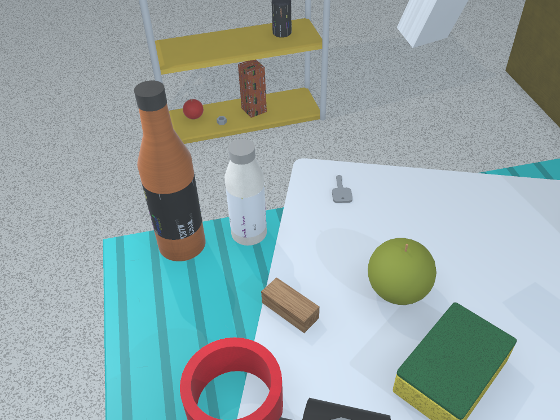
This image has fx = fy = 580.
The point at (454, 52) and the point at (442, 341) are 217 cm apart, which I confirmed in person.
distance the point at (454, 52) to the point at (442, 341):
217 cm.
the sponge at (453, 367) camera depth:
56 cm.
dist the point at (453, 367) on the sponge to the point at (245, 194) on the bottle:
29 cm.
